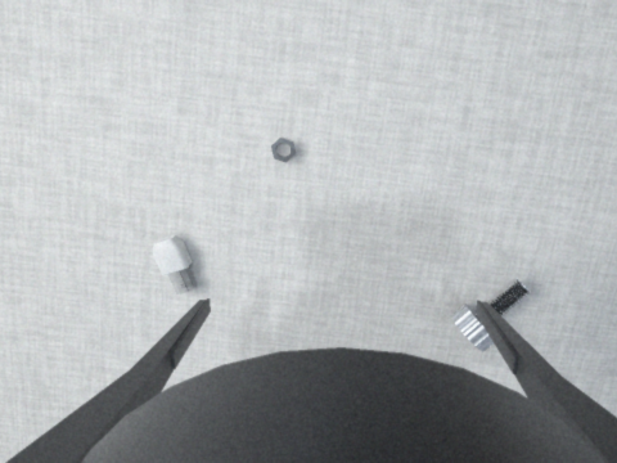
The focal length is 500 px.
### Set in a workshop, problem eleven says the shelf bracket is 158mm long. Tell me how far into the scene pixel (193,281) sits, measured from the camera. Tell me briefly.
Pixel (193,281) sits about 315mm away.

